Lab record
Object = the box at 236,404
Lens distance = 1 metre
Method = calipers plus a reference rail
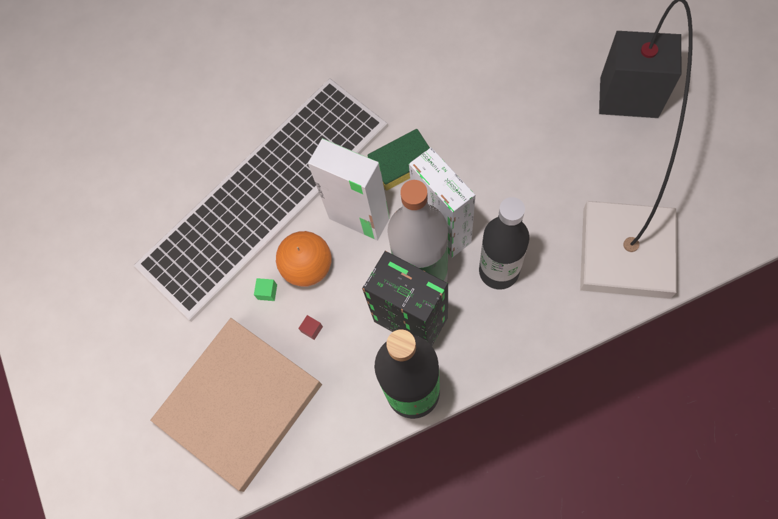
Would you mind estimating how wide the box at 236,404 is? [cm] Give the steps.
Distance = 100.0 cm (your figure)
Endpoints: (189, 370), (282, 438)
Apparent size = √((282 − 189)² + (438 − 370)²) = 115 px
Focal length ≈ 740 px
Actual size = distance × apparent size ÷ focal length = 100.0 × 115 ÷ 740 = 15.5 cm
